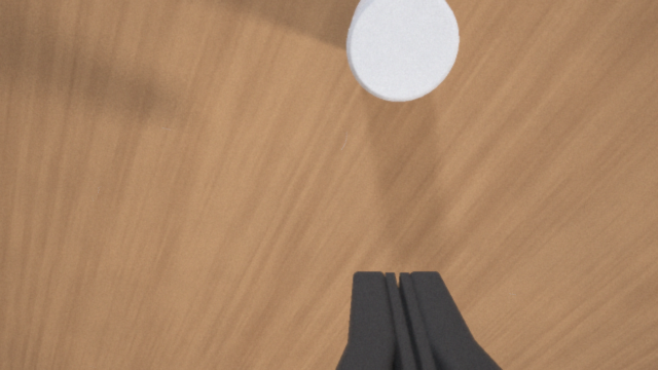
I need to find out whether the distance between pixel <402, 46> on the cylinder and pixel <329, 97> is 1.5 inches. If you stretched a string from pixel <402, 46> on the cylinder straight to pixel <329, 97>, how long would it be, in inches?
approximately 2.3 inches
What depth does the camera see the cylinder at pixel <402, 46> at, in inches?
approximately 3.3 inches
